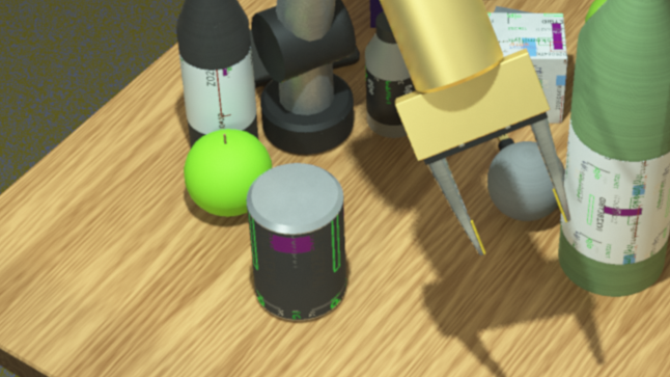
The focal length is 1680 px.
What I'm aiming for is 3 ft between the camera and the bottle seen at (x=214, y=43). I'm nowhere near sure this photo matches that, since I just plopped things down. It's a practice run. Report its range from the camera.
4 ft

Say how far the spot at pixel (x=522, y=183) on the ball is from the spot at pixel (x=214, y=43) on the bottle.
1 ft

